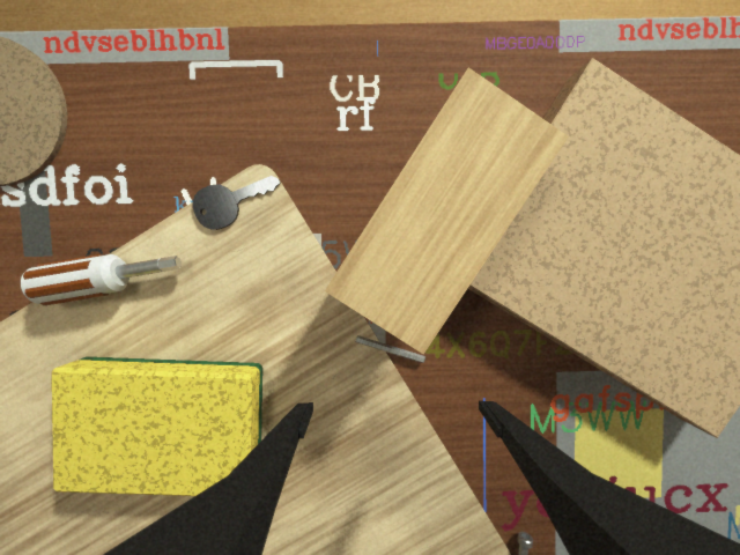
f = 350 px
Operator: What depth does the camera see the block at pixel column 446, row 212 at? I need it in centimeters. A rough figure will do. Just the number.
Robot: 15
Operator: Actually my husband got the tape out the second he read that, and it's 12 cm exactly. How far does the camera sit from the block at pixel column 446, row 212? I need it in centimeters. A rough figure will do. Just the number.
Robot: 12
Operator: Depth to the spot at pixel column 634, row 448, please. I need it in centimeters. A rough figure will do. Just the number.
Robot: 19
